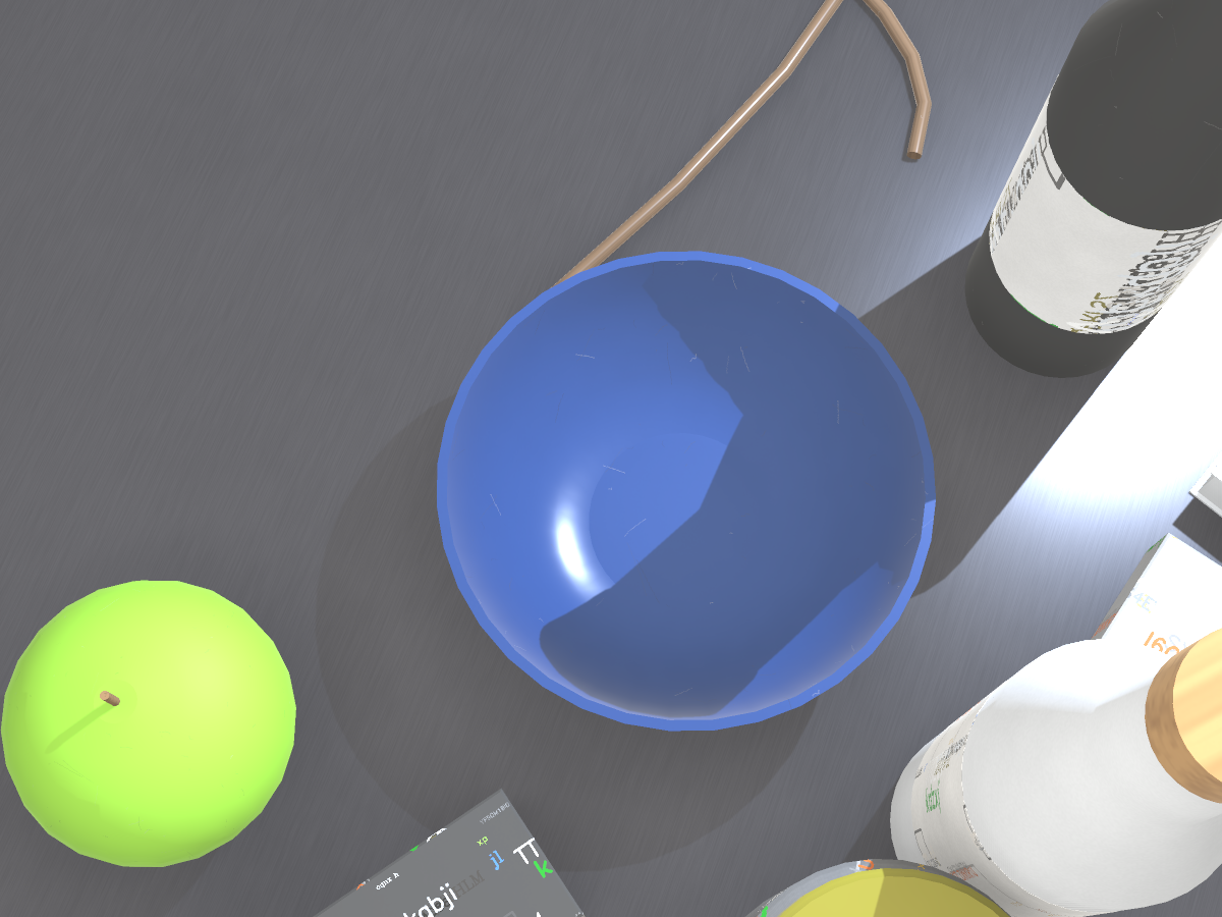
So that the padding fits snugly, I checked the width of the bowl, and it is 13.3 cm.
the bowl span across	13.3 cm
